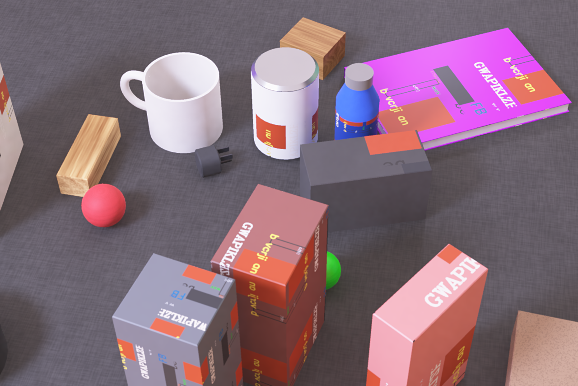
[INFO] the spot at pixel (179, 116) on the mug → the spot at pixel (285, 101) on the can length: 12.3 cm
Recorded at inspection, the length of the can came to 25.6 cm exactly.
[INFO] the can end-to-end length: 25.6 cm
